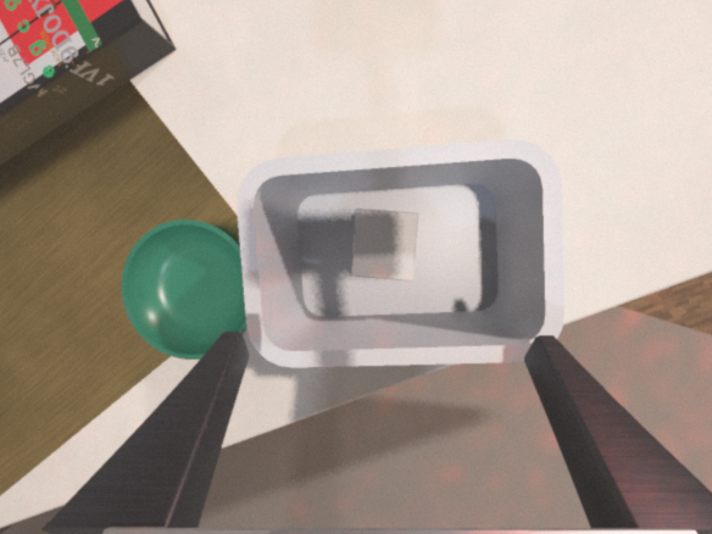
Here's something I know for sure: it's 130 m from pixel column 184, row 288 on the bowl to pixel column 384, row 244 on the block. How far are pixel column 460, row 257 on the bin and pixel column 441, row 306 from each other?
31mm
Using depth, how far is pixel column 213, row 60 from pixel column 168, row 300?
150mm
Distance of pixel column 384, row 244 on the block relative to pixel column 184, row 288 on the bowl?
About 133mm, going by the photo. Is 130 m a typo?
